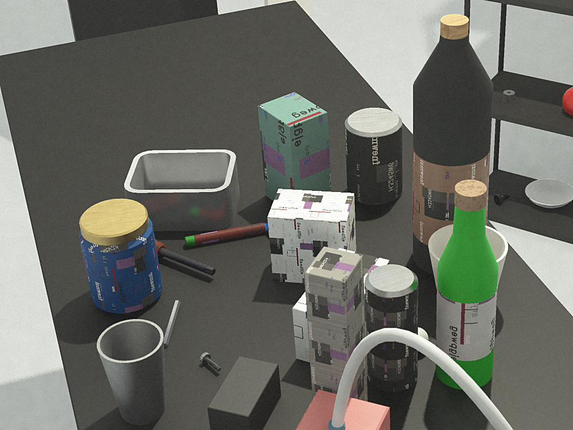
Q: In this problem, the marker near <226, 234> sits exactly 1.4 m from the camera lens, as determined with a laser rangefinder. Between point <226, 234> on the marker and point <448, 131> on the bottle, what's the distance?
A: Straight line: 0.35 m.
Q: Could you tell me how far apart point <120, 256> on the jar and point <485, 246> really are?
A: I get 0.42 m.
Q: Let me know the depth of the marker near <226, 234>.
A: I'll go with the given 1.4 m.
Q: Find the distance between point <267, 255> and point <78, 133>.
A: It comes to 0.46 m.
